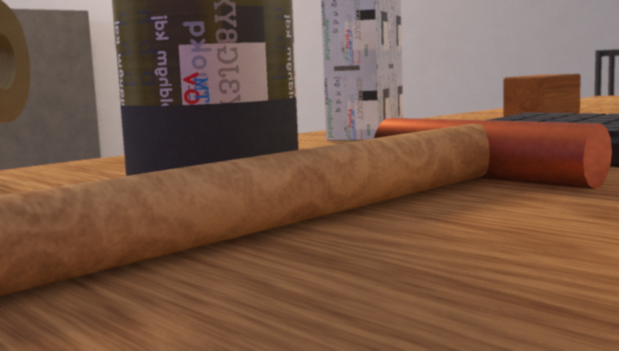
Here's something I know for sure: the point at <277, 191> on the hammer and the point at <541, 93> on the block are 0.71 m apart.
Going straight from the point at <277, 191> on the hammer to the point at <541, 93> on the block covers 0.71 m.
